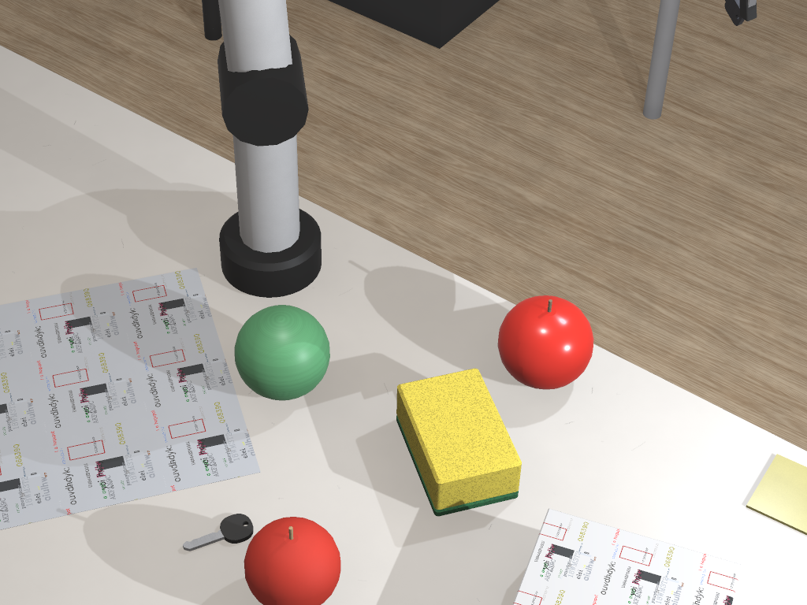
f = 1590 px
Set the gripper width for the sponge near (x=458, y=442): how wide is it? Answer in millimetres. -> Something like 66 millimeters.
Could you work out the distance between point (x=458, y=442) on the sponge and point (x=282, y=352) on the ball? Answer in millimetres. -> Roughly 134 millimeters.
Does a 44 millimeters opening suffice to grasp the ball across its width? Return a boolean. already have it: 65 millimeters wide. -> false
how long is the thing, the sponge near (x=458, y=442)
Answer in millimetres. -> 96 millimeters end to end.
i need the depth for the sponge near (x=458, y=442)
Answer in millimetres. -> 1053 millimeters.
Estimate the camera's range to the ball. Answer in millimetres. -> It's 1080 millimeters away.
